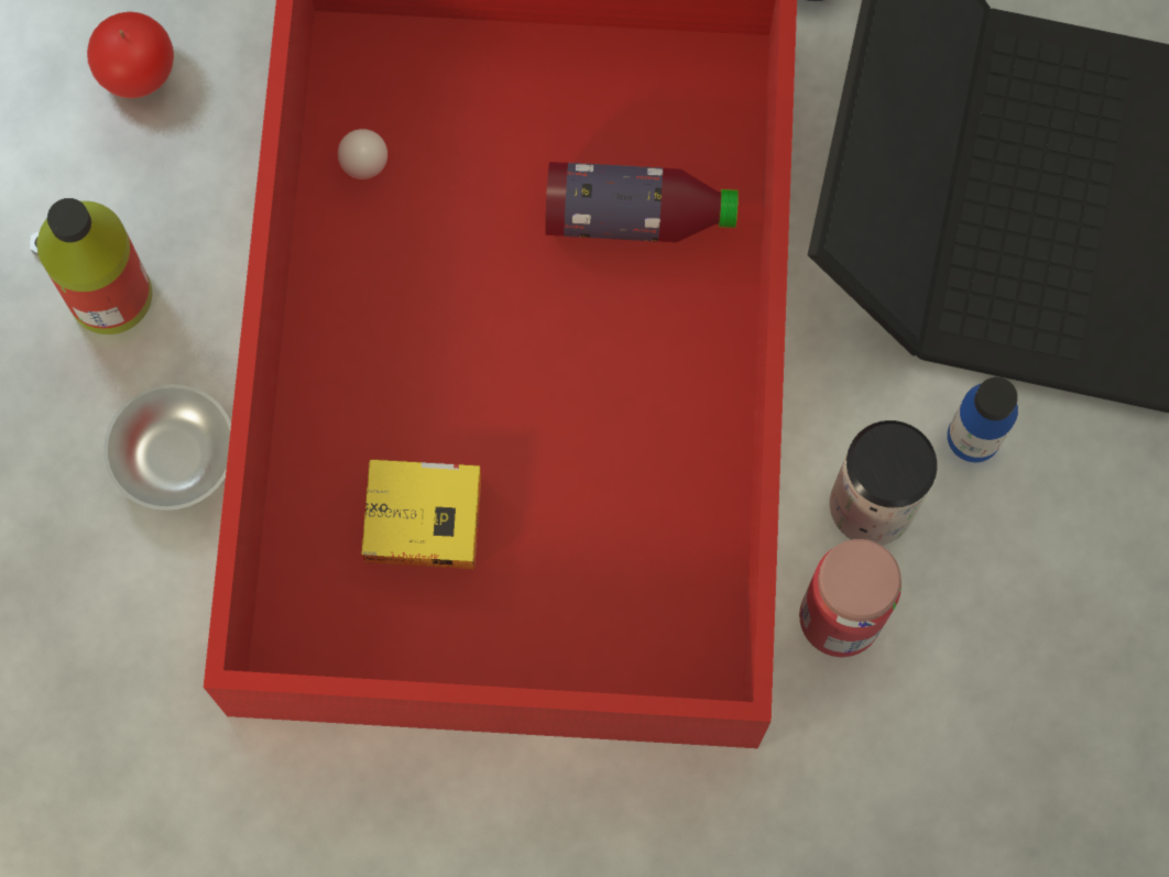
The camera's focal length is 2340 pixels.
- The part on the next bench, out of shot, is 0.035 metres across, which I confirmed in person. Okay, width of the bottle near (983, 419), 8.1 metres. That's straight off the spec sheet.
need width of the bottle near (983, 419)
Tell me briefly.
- 8.1 metres can't be right. It looks like about 0.04 metres.
